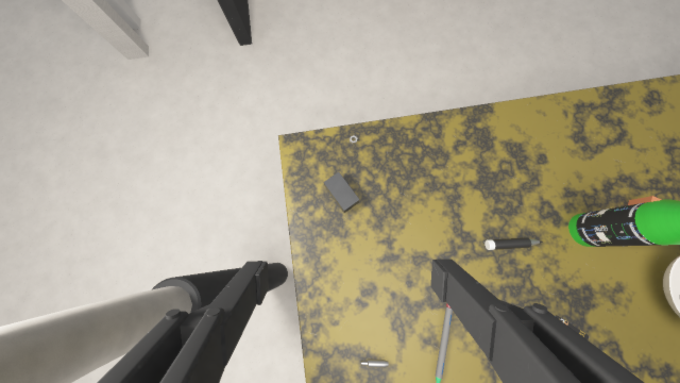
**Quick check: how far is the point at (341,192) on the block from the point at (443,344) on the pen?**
About 27.7 cm, straight-line.

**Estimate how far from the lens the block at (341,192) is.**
About 43.3 cm.

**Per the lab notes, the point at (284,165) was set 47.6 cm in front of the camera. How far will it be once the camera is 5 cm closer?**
That comes to 42.6 cm.

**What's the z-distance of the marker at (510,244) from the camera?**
The depth is 42.3 cm.

